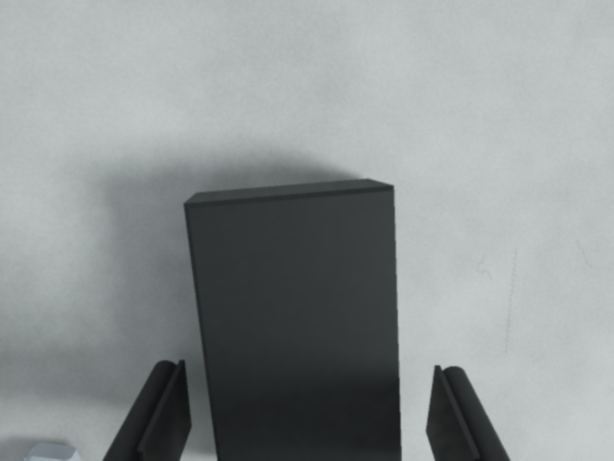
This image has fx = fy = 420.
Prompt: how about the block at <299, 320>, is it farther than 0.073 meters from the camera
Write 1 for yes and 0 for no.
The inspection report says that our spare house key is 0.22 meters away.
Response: 1

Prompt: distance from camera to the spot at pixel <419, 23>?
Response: Depth: 0.11 meters.

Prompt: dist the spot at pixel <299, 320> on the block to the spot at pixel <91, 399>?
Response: Roughly 0.068 meters.

